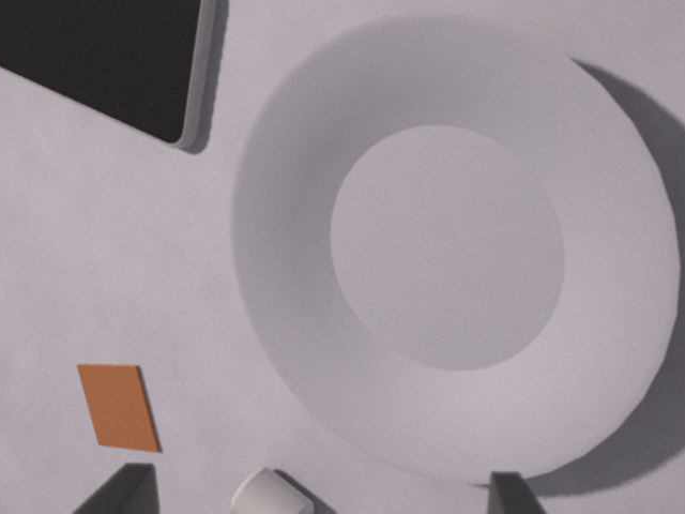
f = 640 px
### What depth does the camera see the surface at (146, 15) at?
27.6 cm

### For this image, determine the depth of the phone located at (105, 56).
29.4 cm

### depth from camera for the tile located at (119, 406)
36.2 cm

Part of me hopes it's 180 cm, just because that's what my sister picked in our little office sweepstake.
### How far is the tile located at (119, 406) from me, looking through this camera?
36.2 cm

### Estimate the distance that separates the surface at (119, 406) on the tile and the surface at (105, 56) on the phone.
18.6 cm

